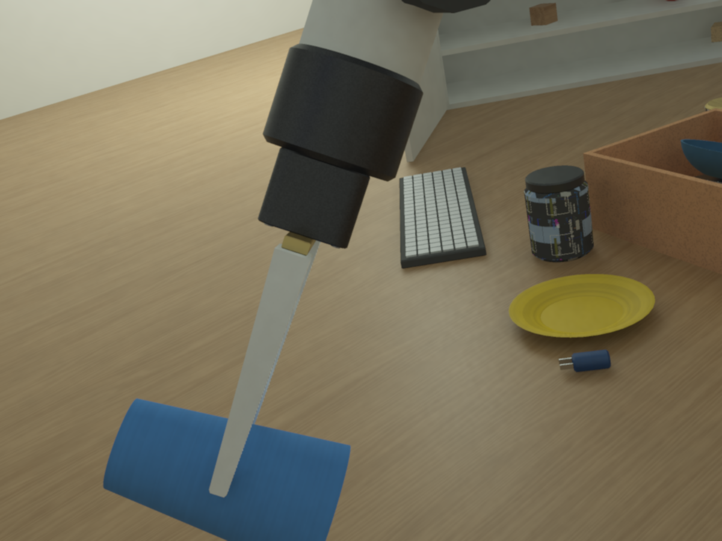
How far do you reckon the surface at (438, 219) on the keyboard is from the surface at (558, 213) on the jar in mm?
My estimate is 295 millimetres.

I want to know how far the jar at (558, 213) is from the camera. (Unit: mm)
The camera is 1304 millimetres from the jar at (558, 213).

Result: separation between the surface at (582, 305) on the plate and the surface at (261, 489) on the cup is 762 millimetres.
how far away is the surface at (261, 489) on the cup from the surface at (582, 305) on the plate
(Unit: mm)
According to the information above, 762 millimetres.

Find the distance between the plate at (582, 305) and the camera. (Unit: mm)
1118 millimetres.

